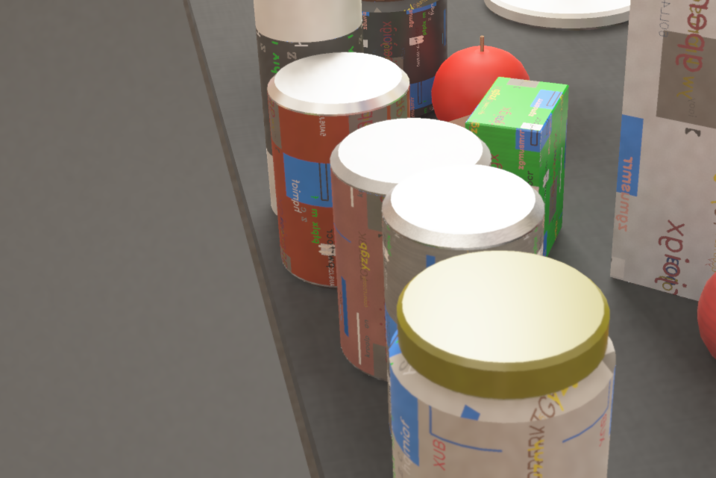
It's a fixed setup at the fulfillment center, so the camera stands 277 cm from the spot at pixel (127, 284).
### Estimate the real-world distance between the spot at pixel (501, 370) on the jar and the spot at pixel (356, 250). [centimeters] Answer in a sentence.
It comes to 23 cm.

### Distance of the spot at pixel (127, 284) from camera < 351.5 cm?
Yes.

